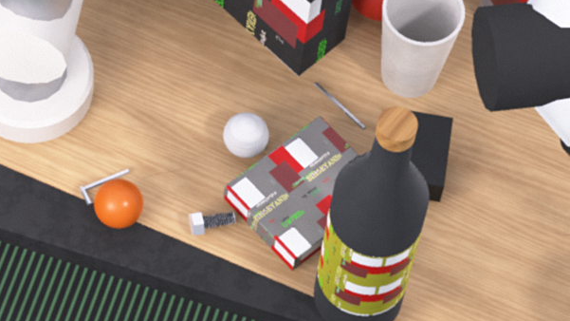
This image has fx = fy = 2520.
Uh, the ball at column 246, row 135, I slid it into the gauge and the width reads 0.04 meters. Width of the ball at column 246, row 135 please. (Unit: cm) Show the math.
Real size = 4.0 cm (as stated)
There's nothing to calculate: the width is 4.0 cm.
